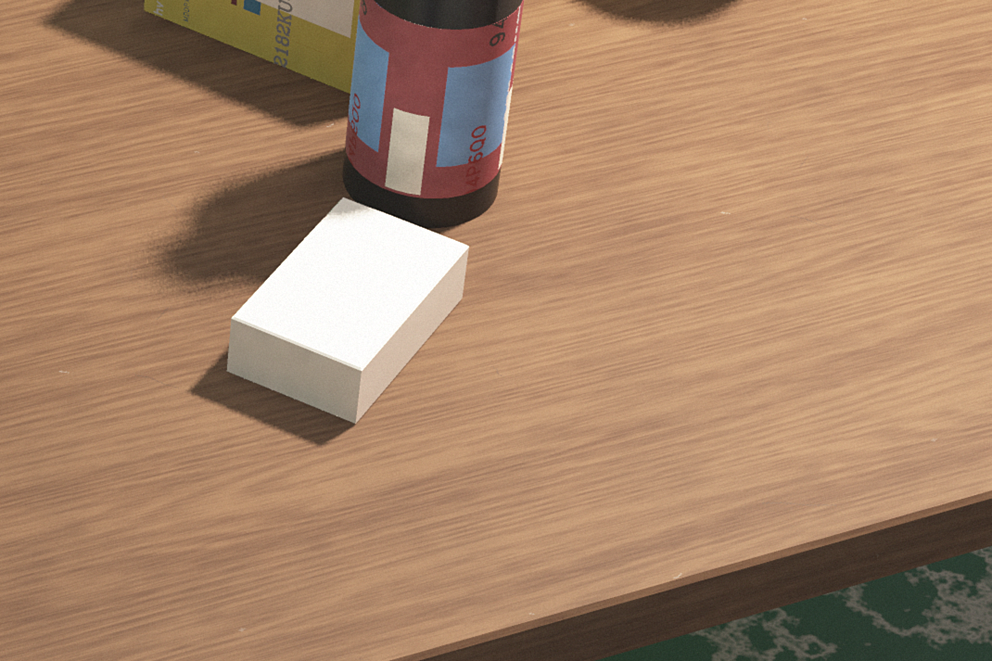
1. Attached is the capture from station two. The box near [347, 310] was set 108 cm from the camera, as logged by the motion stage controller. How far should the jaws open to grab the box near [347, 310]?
~4 cm.
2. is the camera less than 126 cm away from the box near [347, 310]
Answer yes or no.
Yes.
